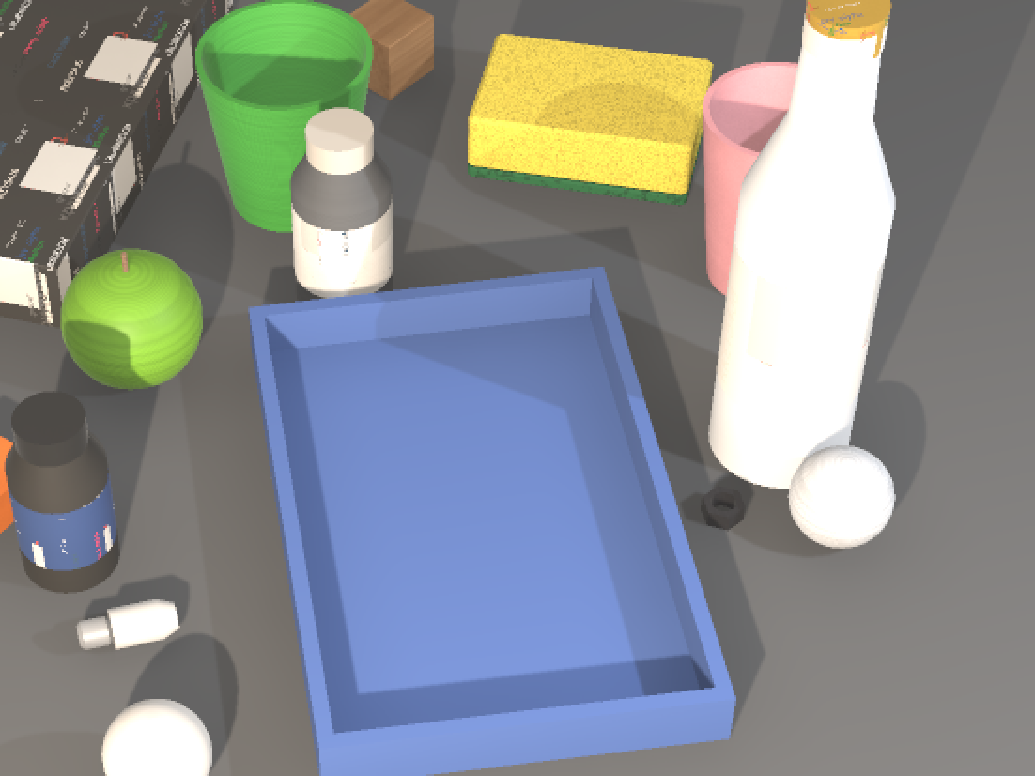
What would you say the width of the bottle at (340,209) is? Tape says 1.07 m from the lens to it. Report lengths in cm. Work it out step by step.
Distance from the camera = 107.0 cm (given)
Edges: (292, 203), (391, 203)
Size in the image = 391 - 292 = 99 px
Focal length ≈ 2410 px
Actual size = distance from the camera × size in the image / focal length = 107.0 × 99 / 2410 = 4.4 cm
